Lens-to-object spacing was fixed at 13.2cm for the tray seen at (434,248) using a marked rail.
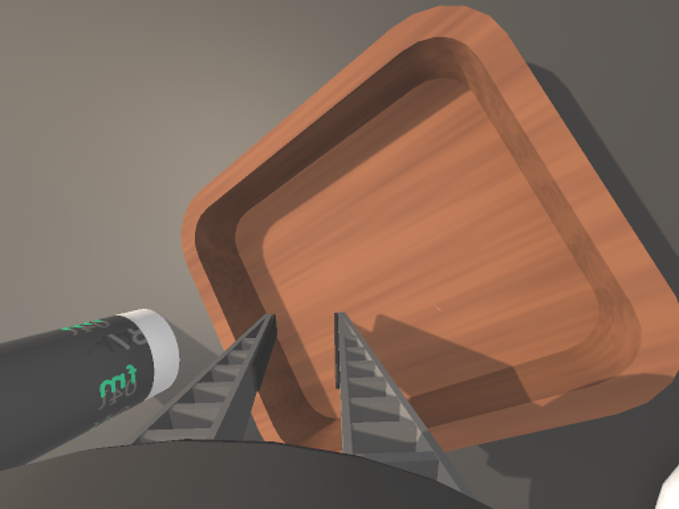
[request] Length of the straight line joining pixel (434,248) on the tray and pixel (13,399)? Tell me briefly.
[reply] Straight line: 20cm.
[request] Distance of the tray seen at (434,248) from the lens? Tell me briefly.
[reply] The answer is 13.2cm.
